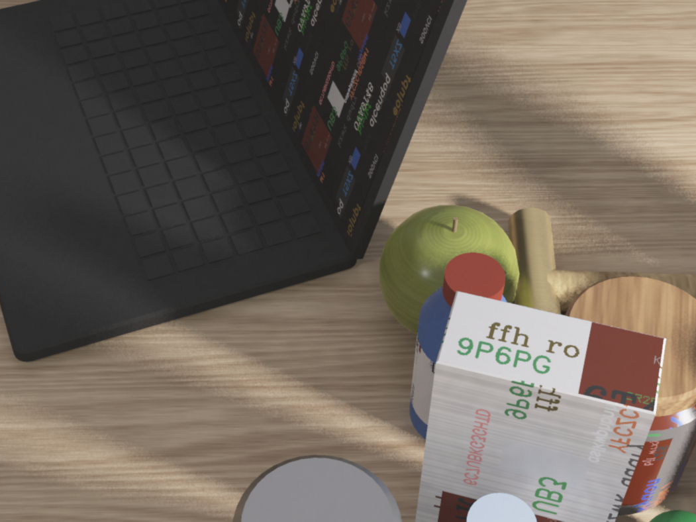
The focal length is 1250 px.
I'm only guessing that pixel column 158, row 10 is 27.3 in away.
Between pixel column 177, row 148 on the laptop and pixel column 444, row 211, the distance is 8.1 in.
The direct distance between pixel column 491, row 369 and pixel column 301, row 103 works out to 13.5 in.
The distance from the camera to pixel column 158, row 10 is 36 in.
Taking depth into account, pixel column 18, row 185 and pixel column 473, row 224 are 11.8 in apart.
